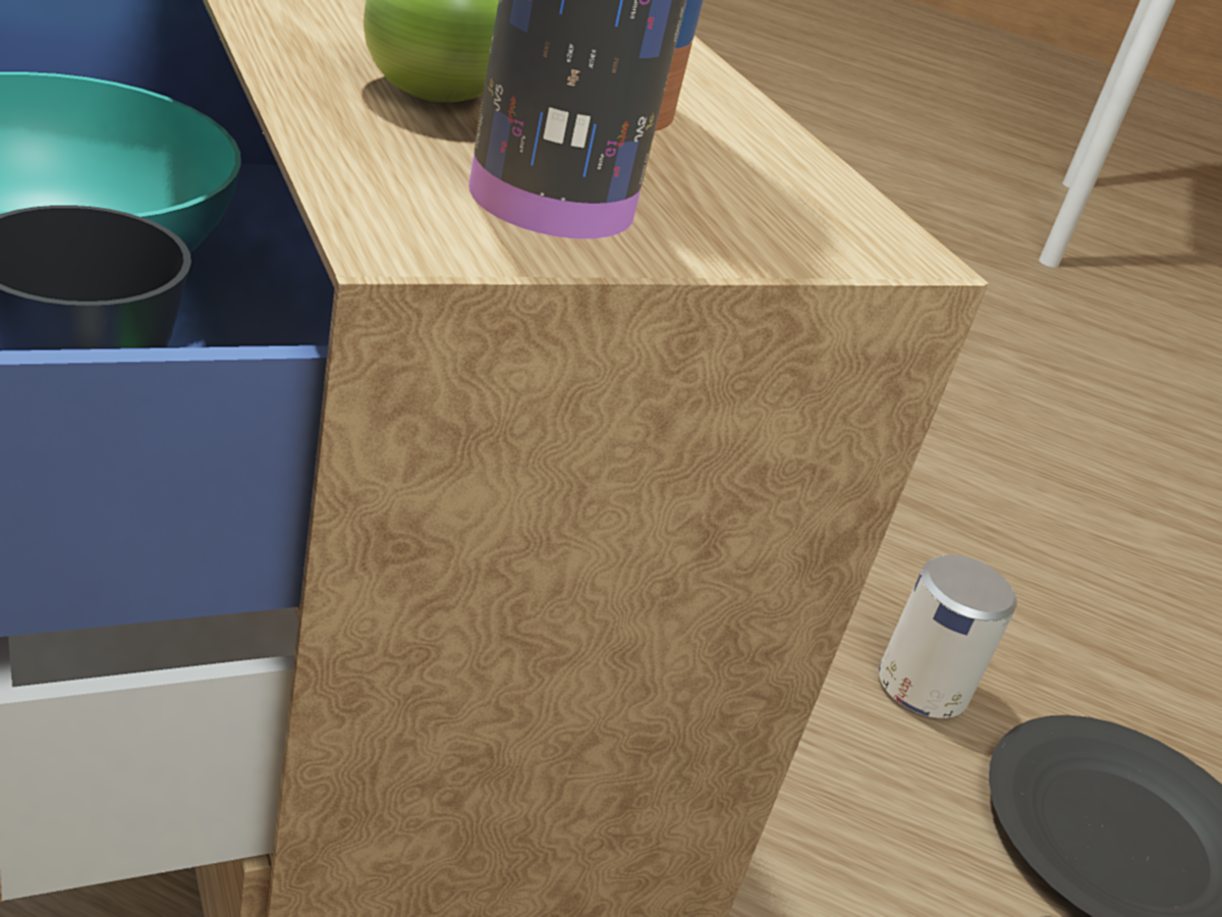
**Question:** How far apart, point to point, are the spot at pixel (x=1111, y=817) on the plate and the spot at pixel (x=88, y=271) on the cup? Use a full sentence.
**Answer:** The segment joining the spot at pixel (x=1111, y=817) on the plate and the spot at pixel (x=88, y=271) on the cup has a length of 79.1 centimetres.

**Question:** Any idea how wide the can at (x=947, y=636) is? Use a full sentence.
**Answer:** The span of the can at (x=947, y=636) from edge to edge is 7.2 centimetres.

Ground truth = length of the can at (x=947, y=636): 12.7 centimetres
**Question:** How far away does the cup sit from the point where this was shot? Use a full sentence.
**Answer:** The camera is separated from the cup by 62 centimetres.

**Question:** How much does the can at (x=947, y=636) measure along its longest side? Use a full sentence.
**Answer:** The true length of the can at (x=947, y=636), not its pixel size, is 12.7 centimetres.

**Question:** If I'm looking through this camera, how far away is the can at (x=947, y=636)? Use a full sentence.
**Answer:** The distance from the camera to the can at (x=947, y=636) is 98.9 centimetres.

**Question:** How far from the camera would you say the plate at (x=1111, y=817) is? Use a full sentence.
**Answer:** Relative to the camera, the plate at (x=1111, y=817) sits at a depth of 98.2 centimetres.

